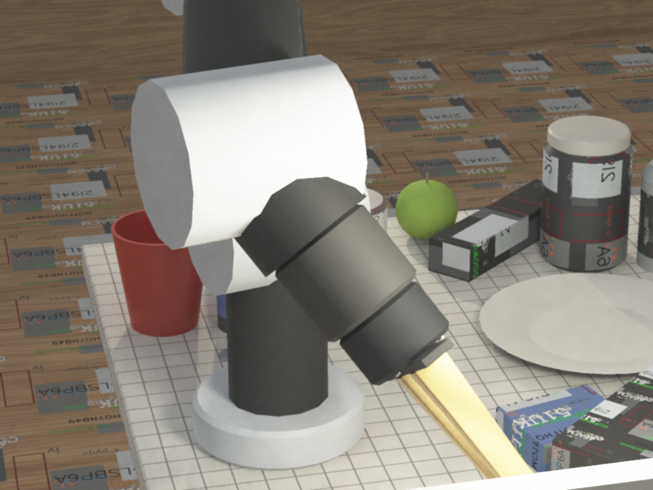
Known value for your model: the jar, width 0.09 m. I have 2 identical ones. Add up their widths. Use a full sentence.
It works out to 0.18 m.
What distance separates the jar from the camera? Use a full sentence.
The range from the camera to the jar is 1.96 m.
